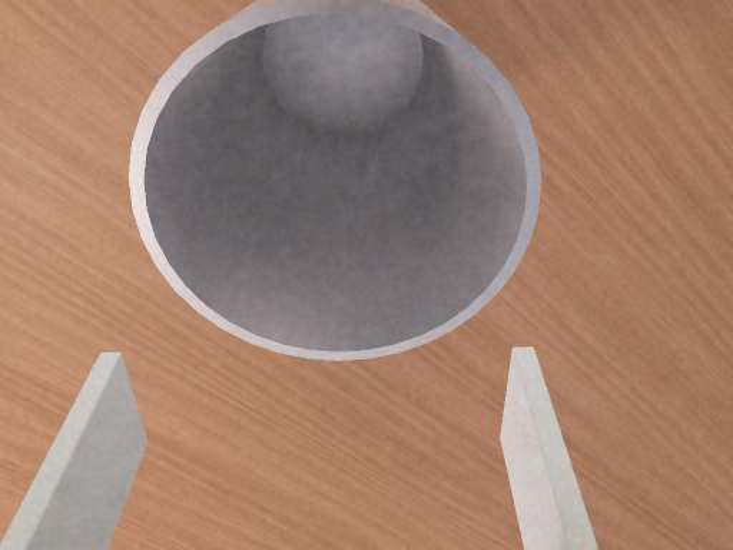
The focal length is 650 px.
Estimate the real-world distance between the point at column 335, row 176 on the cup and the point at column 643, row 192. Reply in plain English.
Estimated: 12.6 cm.

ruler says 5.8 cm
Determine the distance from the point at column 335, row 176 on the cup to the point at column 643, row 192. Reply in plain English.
The stated value is 5.8 cm.

